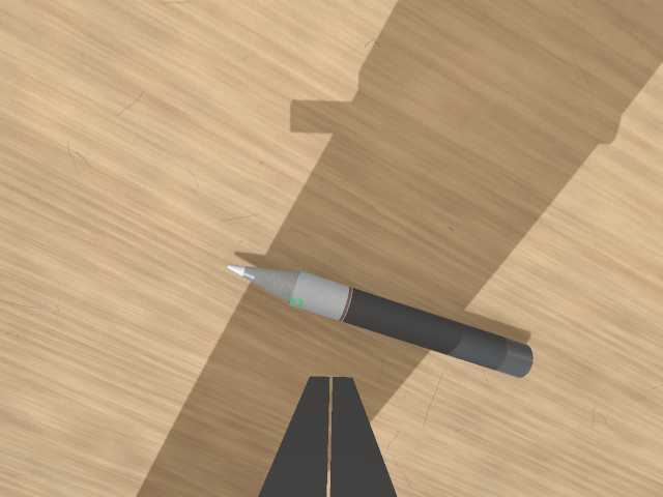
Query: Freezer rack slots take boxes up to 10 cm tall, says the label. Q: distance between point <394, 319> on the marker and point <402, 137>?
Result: about 7.6 cm
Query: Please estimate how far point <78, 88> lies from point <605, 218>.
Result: about 22 cm
